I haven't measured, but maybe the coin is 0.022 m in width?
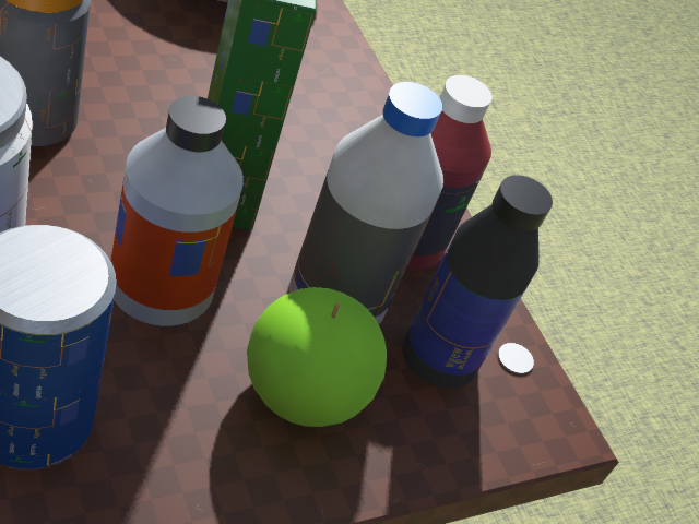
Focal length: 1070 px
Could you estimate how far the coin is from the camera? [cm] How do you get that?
Real size: about 2.3 cm
Opposite edges: (499, 350), (532, 366)
Size in the image = sqrt((532 - 499)^2 + (366 - 350)^2) = 37 px
Distance = focal length * real size / size in the image = 1070 * 2.3 / 37 = 66.5 cm
